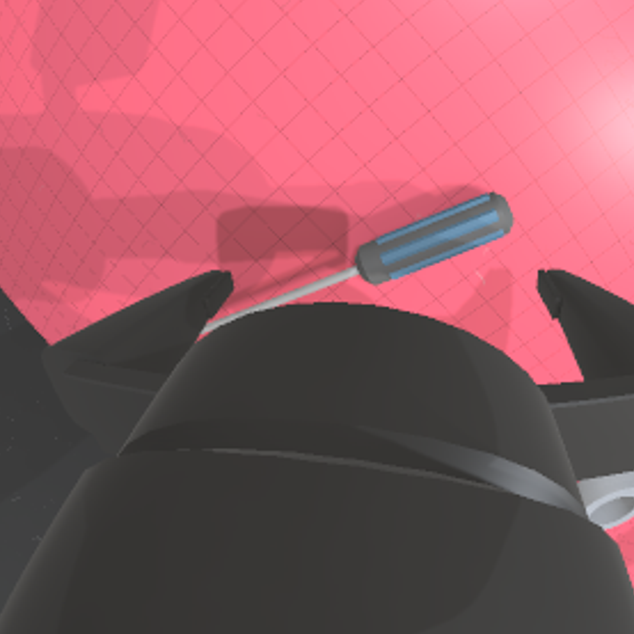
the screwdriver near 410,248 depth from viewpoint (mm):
136
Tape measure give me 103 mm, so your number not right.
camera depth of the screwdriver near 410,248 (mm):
103
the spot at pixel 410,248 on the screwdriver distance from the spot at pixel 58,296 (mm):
136
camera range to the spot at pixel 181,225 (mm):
125
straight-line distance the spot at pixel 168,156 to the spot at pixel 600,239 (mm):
127
